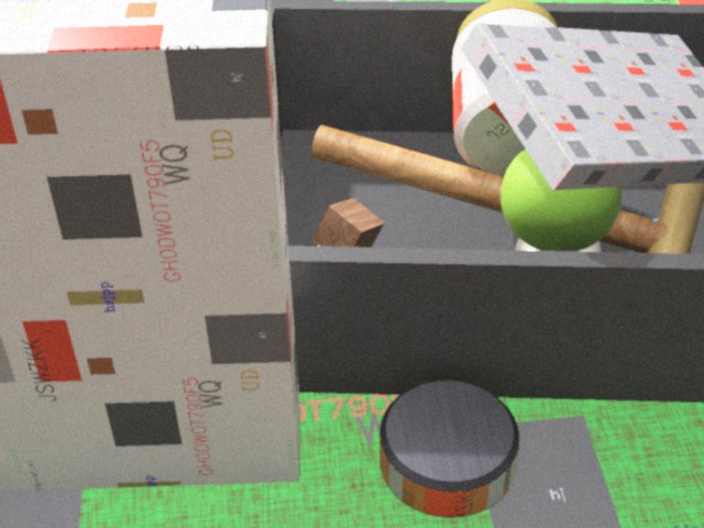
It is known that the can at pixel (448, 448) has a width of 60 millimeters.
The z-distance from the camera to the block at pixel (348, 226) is 537 millimeters.
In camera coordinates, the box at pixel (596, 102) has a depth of 518 millimeters.
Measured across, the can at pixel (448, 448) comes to 60 millimeters.
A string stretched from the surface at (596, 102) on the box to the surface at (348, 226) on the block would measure 128 millimeters.
